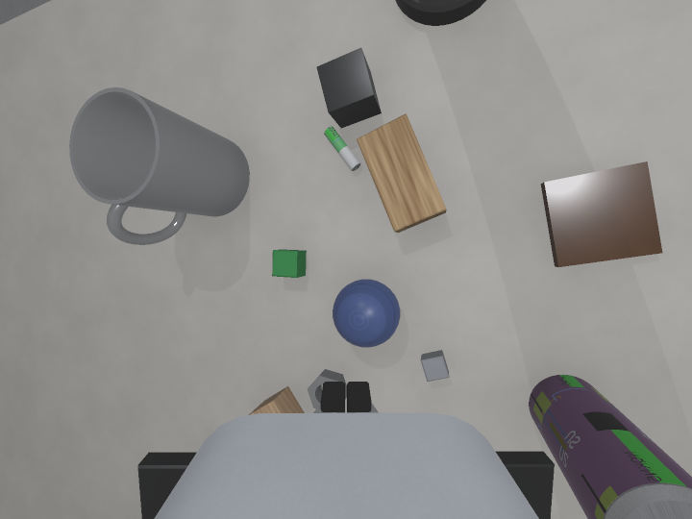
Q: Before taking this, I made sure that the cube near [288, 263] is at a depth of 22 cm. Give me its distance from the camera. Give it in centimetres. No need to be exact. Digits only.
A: 22
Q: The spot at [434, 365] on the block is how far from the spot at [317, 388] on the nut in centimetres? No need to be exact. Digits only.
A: 8
